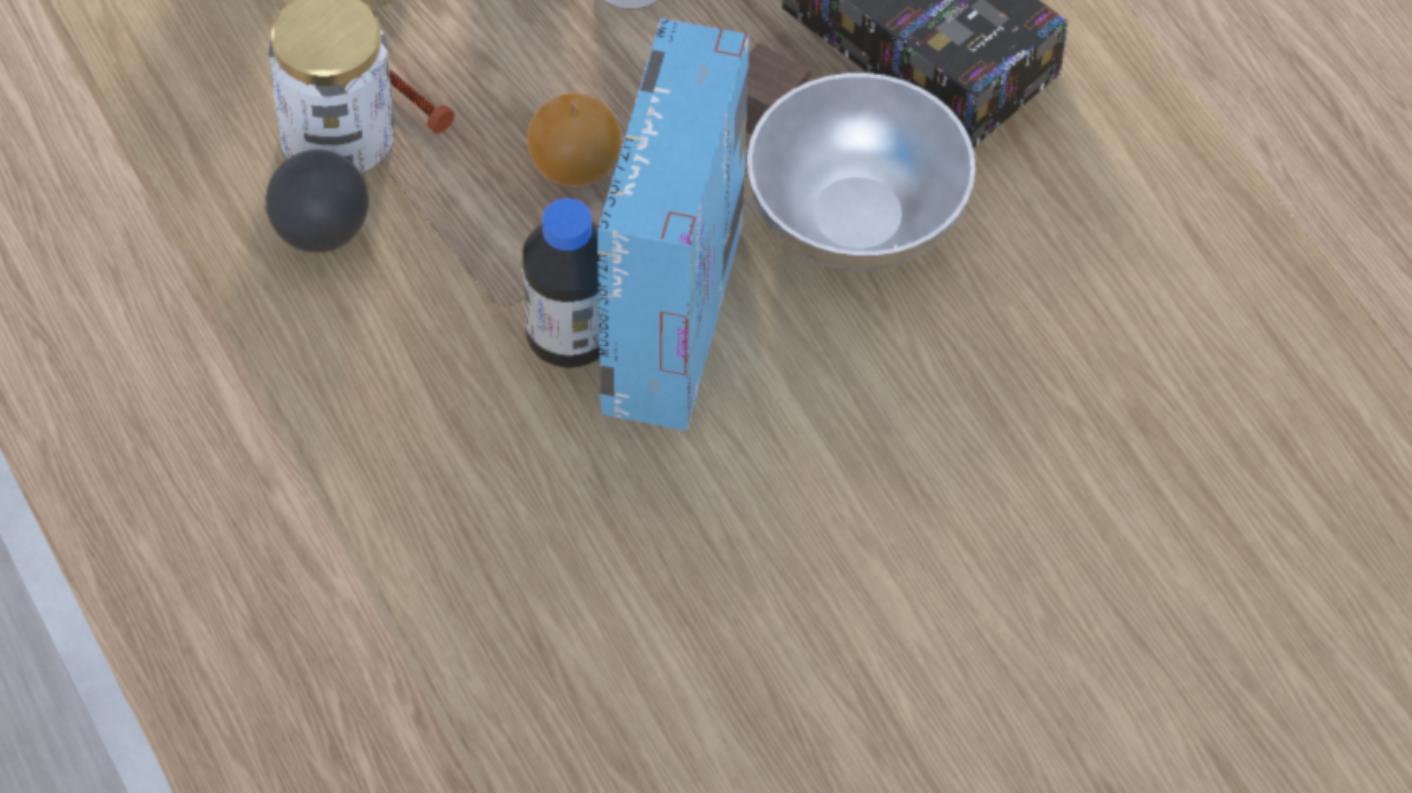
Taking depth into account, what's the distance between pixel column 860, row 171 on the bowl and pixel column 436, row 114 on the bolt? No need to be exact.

0.3 meters

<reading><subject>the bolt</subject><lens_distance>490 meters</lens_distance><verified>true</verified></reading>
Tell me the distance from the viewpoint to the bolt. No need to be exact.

About 2.5 meters, going by the photo. Is 490 meters a typo?

